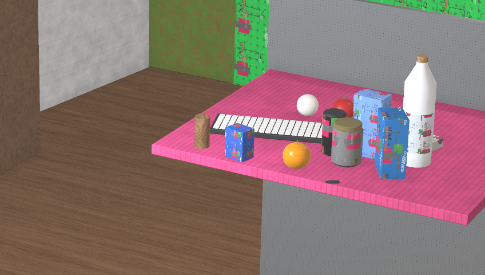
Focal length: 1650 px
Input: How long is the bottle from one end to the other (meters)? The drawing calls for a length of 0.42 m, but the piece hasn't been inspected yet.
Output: approximately 0.32 m
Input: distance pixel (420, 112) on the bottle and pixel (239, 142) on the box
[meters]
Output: approximately 0.5 m
